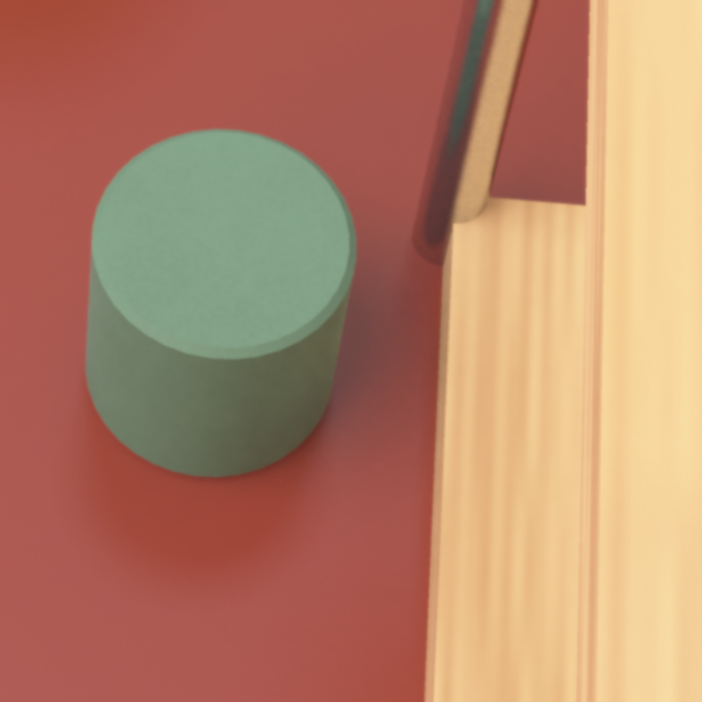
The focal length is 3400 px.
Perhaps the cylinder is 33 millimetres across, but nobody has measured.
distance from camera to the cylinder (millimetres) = 488
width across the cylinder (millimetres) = 37
